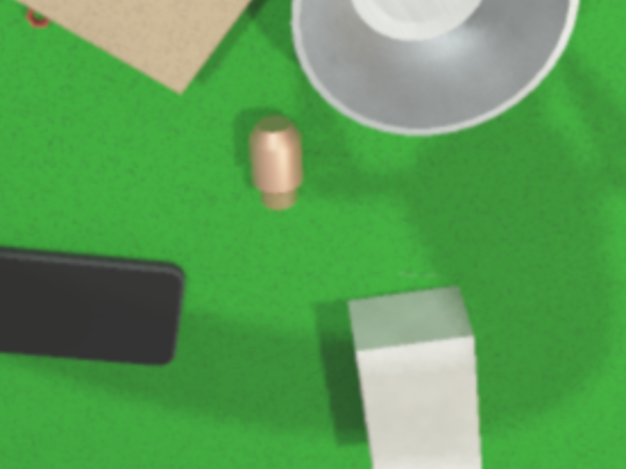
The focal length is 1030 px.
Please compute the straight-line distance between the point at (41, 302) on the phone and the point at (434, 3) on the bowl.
about 0.251 meters
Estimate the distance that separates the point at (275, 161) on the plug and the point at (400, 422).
about 0.171 meters
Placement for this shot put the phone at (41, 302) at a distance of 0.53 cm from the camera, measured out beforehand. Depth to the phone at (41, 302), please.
I think there's been a mix-up: it looks like 0.533 meters, not 0.53 cm.
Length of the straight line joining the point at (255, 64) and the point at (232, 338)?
about 0.17 meters
